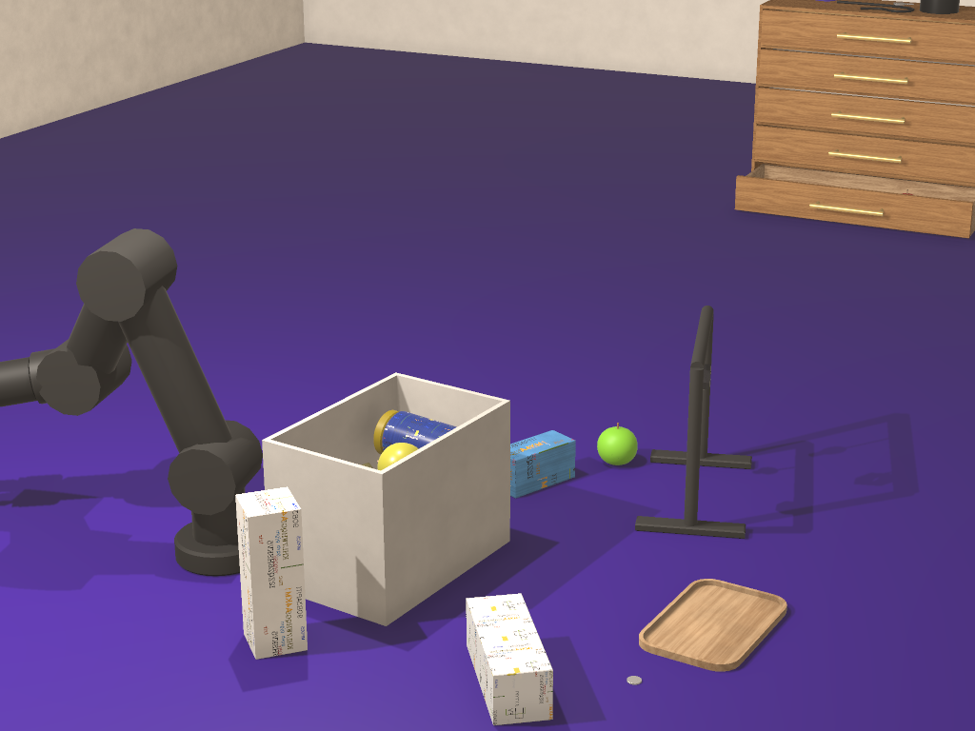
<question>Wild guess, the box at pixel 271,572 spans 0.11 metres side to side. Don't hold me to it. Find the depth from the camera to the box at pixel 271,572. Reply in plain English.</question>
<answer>The box at pixel 271,572 sits 2.2 metres from the camera.</answer>
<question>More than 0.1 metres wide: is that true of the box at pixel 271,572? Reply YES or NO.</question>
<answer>NO.</answer>
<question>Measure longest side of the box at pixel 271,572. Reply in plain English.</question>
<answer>The longest visible dimension of the box at pixel 271,572 is 0.21 metres.</answer>
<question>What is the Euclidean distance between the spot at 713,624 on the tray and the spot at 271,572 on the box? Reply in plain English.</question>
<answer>The distance from the spot at 713,624 on the tray to the spot at 271,572 on the box is 0.58 metres.</answer>
